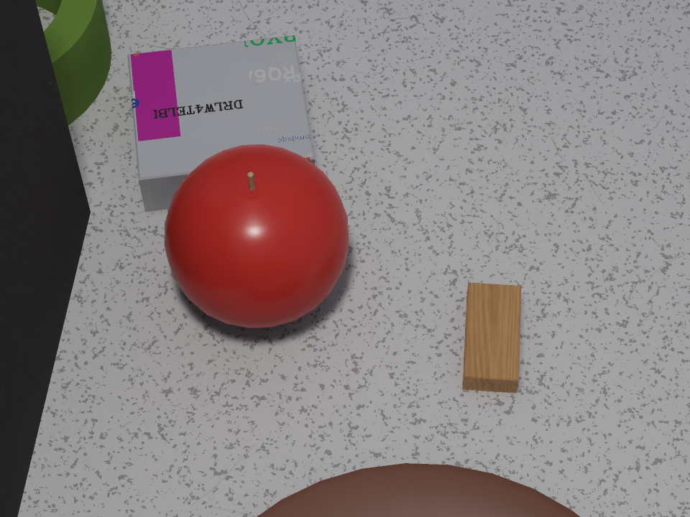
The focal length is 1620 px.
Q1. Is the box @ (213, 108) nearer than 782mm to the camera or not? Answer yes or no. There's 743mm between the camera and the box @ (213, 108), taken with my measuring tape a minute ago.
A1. yes

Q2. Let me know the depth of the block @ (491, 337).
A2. about 695mm

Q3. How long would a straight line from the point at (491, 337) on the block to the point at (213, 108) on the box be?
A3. about 168mm

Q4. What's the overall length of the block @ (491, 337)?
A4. about 48mm

